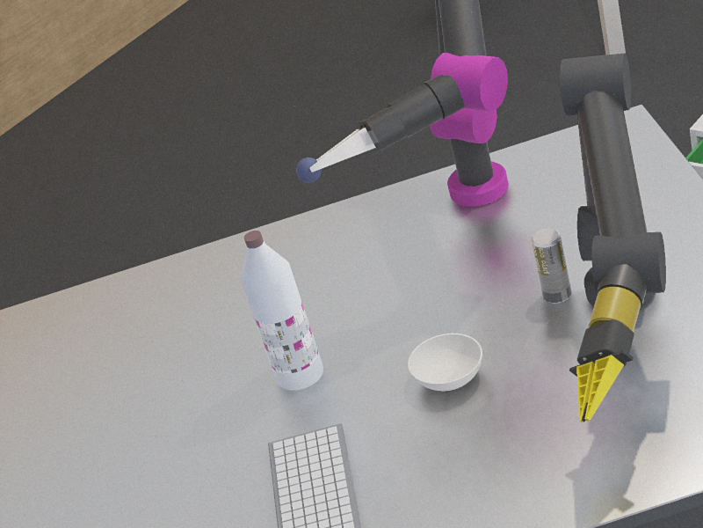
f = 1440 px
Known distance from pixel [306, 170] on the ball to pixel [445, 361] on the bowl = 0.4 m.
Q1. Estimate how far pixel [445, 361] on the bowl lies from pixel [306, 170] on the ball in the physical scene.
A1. 0.4 m

